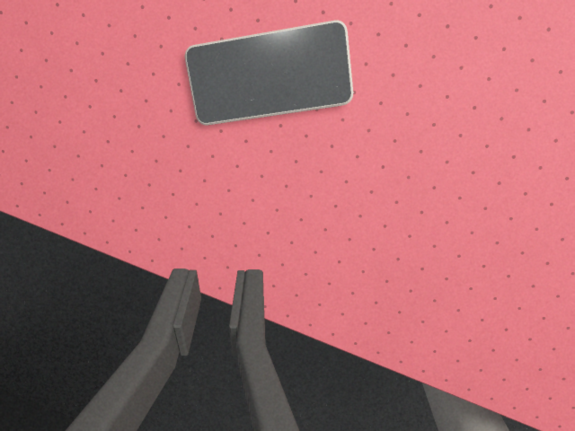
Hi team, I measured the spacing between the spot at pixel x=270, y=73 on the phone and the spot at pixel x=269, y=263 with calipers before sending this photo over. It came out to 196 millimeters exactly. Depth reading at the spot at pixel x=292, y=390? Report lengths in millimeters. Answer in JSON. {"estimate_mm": 1502}
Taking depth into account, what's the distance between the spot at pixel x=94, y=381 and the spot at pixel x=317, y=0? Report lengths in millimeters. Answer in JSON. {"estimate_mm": 1695}
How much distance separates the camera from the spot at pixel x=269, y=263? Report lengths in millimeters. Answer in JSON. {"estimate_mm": 434}
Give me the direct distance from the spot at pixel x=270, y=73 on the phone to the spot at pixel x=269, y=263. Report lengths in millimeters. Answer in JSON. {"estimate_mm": 196}
